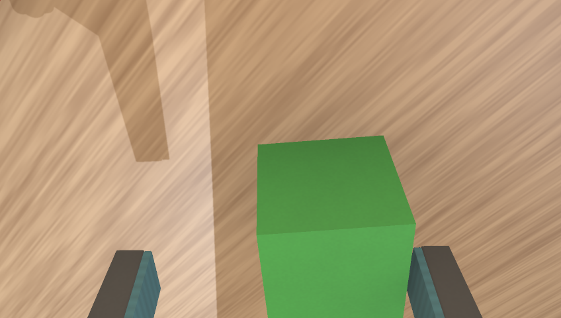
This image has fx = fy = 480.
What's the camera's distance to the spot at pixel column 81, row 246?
Somewhere near 151 mm.
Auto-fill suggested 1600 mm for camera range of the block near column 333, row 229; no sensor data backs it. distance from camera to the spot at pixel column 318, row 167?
120 mm.
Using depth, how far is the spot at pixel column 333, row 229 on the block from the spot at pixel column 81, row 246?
That's roughly 90 mm.
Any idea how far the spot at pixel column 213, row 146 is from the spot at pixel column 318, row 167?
Roughly 30 mm.
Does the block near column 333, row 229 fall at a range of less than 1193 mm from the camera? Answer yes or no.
yes
